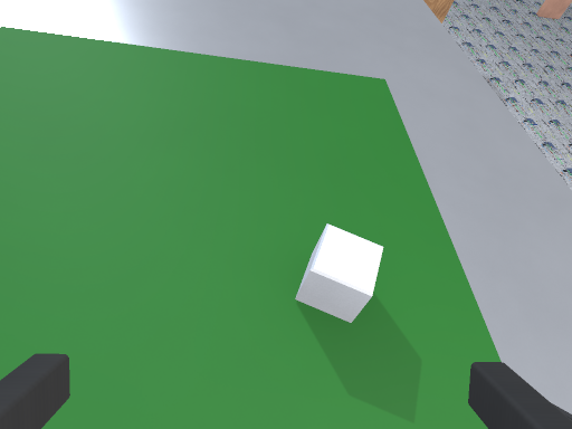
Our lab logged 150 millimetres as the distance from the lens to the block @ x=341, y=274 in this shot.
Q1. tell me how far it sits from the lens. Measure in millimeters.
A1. 150 millimetres.

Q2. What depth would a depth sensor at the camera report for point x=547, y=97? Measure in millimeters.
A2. 1805 millimetres.

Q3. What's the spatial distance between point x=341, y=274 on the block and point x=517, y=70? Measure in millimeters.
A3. 2100 millimetres.

